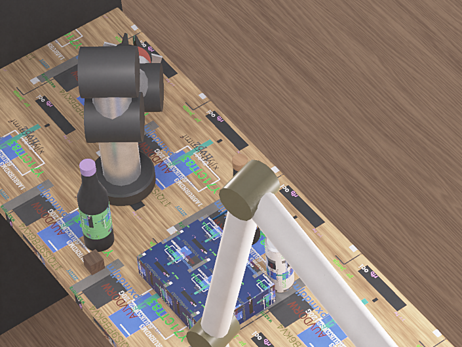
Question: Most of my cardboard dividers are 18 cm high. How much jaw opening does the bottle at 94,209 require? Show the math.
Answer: Depth ≈ 375.8 cm
Endpoints: (79, 207), (108, 202)
Apparent span = √((108 − 79)² + (207 − 202)²) = 29 px
Focal length ≈ 1940 px
Actual span = depth × apparent span ÷ focal length = 375.8 × 29 ÷ 1940 = 5.6 cm
